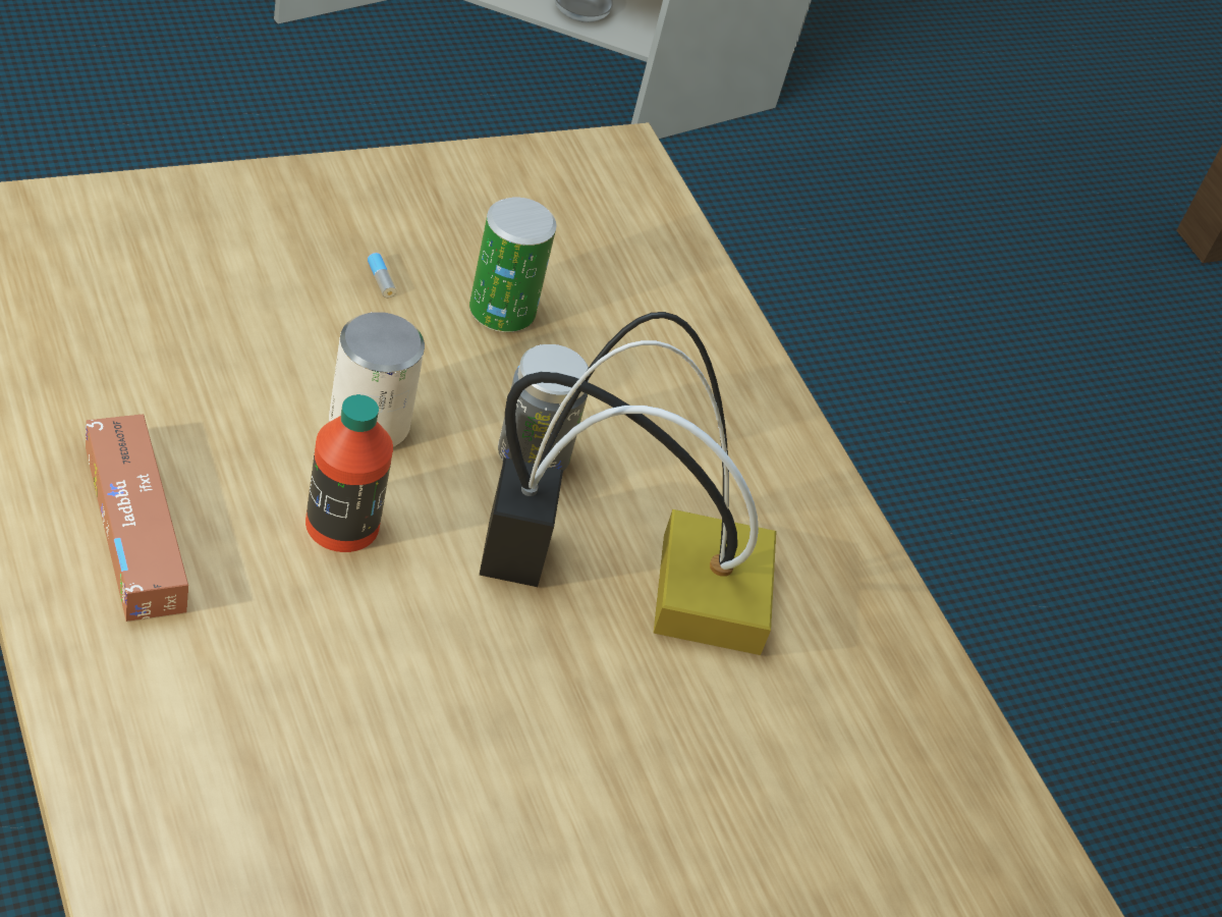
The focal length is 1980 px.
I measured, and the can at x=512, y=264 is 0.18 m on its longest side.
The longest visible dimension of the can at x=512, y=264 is 0.18 m.
